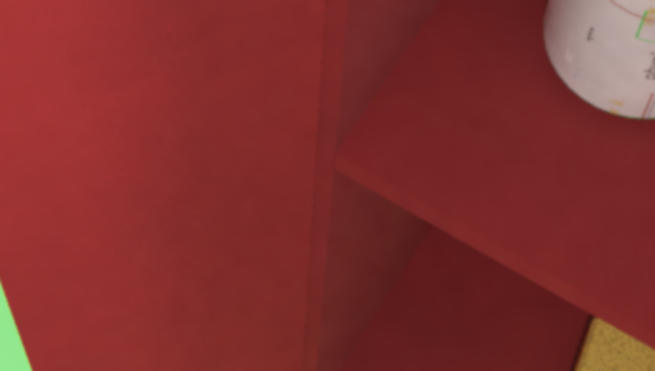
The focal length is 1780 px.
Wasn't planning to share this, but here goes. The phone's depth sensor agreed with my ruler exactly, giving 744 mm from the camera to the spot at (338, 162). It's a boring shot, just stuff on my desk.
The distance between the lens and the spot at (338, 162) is 744 mm.
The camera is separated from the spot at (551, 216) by 730 mm.
